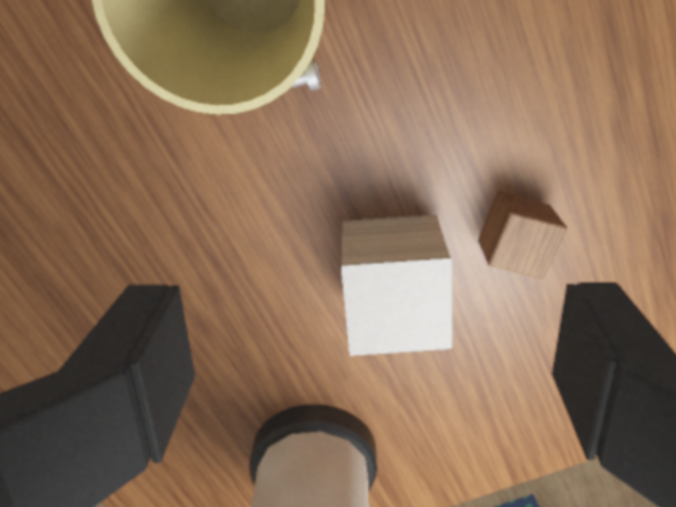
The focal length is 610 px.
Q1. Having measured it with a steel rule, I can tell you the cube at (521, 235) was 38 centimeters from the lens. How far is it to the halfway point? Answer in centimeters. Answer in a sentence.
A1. It works out to 19 centimeters.

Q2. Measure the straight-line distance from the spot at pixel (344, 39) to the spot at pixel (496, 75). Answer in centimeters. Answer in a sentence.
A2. The 3D distance between the spot at pixel (344, 39) and the spot at pixel (496, 75) comes to 9.7 centimeters.

